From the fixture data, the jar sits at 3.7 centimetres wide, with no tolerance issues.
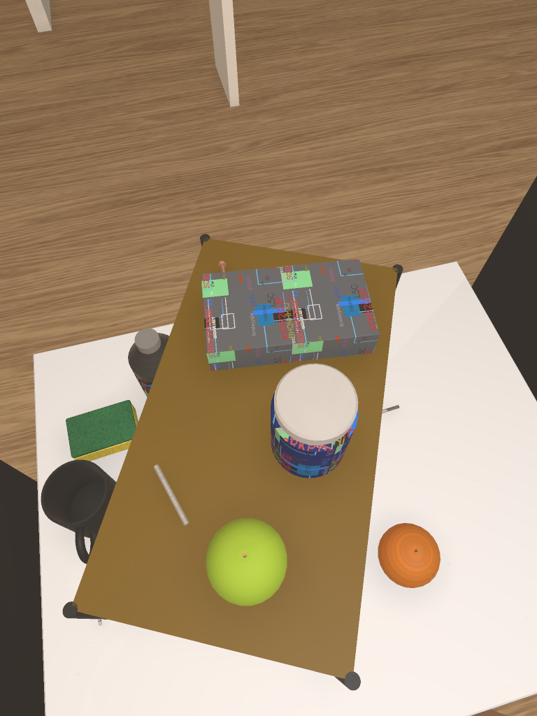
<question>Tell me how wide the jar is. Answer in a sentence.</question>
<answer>That's given as 3.7 centimetres.</answer>
